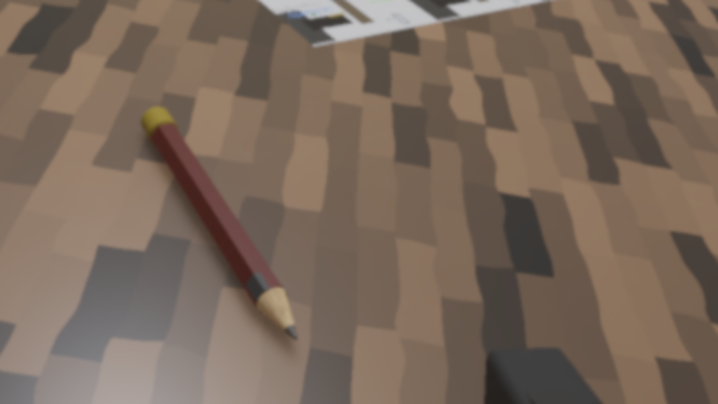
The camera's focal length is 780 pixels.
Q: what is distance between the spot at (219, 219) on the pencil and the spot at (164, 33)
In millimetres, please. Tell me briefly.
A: Around 120 mm.
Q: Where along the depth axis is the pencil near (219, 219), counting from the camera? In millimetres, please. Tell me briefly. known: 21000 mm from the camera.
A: That 21000 mm doesn't fit this picture. I'd estimate 211 mm.
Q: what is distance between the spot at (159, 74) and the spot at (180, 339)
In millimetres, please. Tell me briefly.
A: Around 122 mm.
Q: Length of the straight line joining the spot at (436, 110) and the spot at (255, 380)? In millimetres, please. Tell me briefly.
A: Estimated: 146 mm.
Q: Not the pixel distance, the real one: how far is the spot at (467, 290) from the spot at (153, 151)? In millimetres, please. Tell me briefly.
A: About 106 mm apart.
